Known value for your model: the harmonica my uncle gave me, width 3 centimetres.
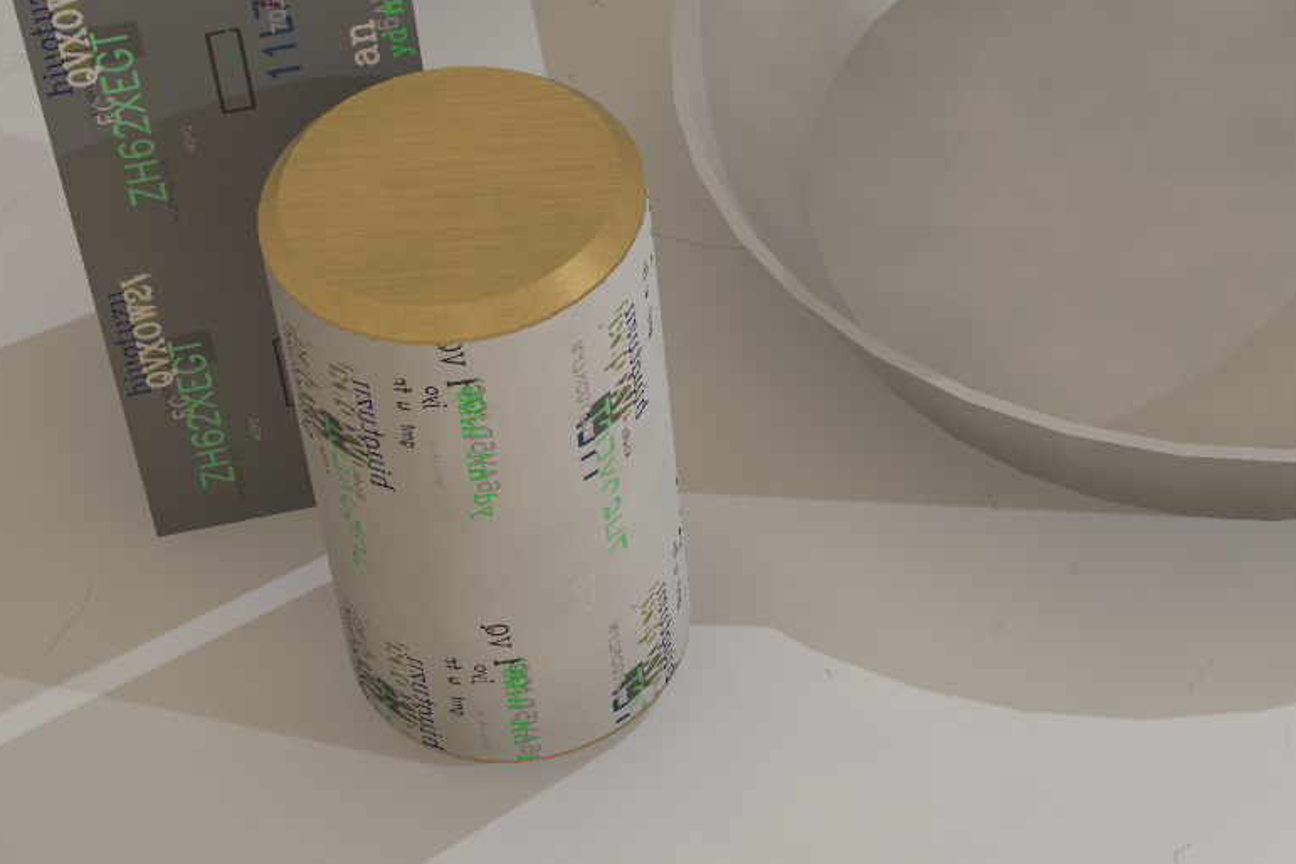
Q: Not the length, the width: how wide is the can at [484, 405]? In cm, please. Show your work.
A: Distance ≈ 57.1 cm
Edge pixels: (301, 433), (667, 396)
Apparent size = √((667 - 301)² + (433 - 396)²) = 368 px
Focal length ≈ 3290 px
Physical size = distance · apparent size / focal length = 57.1 · 368 / 3290 = 6.4 cm
